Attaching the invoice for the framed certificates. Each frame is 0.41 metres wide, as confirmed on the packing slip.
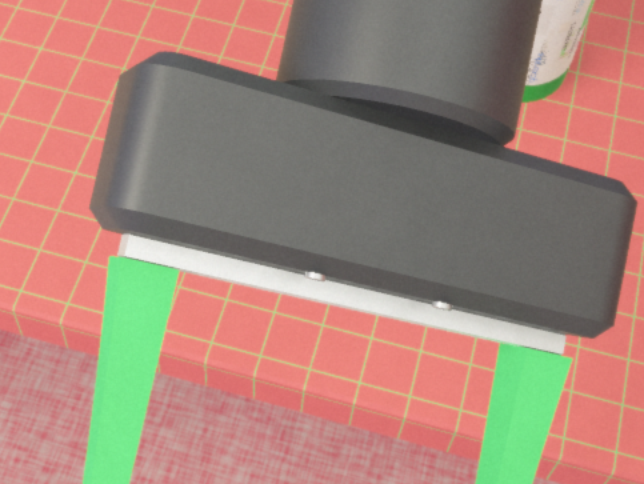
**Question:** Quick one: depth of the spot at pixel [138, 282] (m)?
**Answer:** I'd say 0.262 metres.

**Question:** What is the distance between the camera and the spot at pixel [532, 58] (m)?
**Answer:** Around 0.594 metres.

